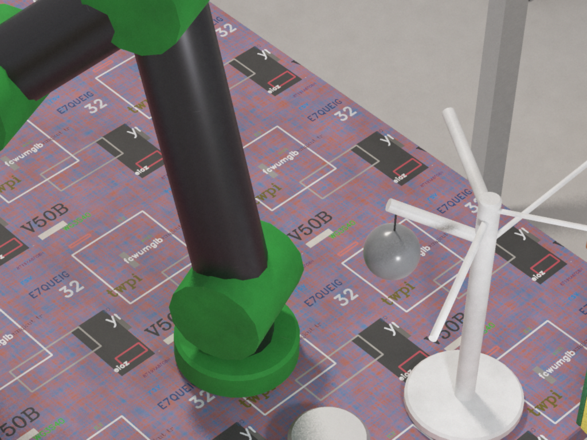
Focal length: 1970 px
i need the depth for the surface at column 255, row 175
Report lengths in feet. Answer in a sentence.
The surface at column 255, row 175 sits 7.6 ft from the camera.

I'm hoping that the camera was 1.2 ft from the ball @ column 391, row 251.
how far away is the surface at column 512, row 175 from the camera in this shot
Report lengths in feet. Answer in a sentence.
The surface at column 512, row 175 is at a depth of 12 ft.

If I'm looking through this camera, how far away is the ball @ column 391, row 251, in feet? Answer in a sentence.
The camera is separated from the ball @ column 391, row 251 by 6.3 ft.

